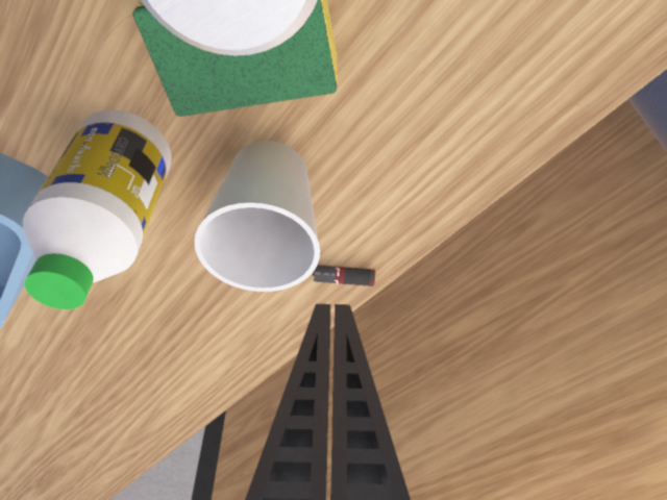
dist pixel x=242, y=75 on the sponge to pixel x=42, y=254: 14.1 centimetres
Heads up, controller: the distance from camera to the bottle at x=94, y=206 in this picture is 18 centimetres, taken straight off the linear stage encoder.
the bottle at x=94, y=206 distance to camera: 18 centimetres
